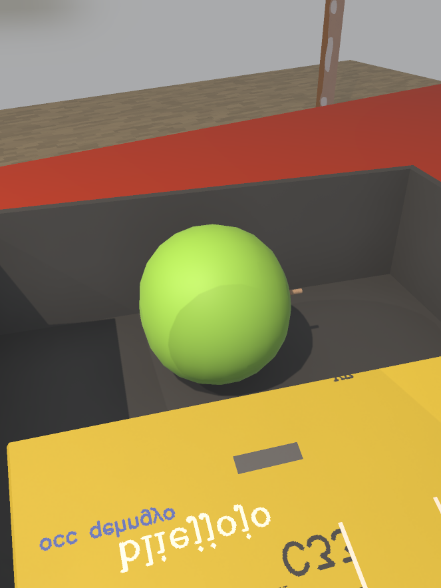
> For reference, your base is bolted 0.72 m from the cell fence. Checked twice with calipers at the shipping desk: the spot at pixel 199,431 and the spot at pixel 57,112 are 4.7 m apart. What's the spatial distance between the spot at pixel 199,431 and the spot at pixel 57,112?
4.7 m
